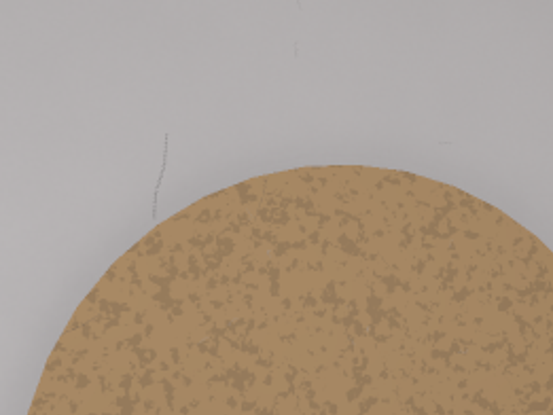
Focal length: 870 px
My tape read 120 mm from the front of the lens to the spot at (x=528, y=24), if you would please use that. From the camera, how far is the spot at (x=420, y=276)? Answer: 107 mm.
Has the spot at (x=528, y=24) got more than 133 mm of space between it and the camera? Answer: No.
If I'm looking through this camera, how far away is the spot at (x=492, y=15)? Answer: 120 mm.
